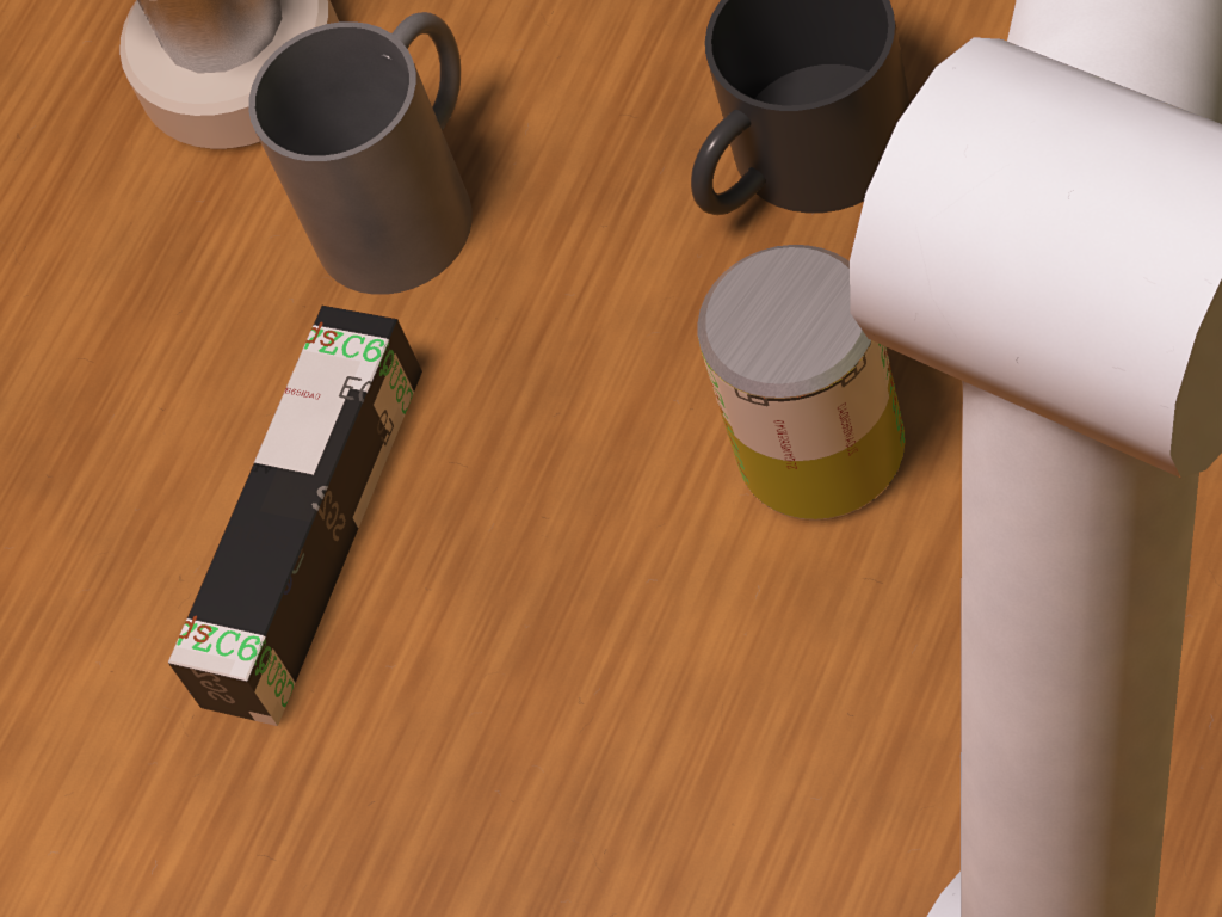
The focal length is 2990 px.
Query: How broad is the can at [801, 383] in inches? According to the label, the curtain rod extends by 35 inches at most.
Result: 2.8 inches
